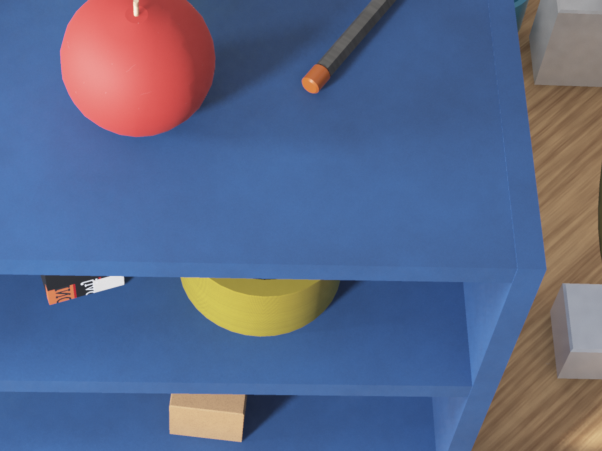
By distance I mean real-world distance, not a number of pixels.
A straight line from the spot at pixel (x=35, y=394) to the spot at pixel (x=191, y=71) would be 341 mm long.
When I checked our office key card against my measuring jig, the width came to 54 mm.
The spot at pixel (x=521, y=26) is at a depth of 1380 mm.
